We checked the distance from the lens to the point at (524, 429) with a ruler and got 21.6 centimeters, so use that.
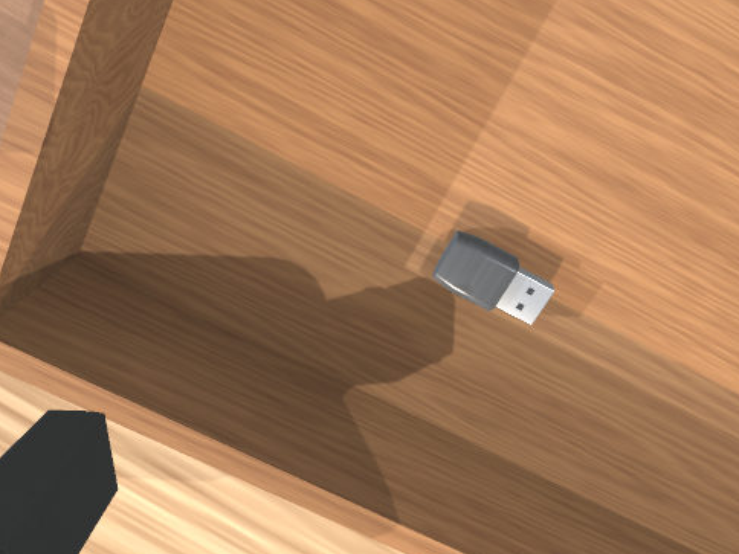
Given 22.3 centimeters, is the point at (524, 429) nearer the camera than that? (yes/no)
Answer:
Yes.
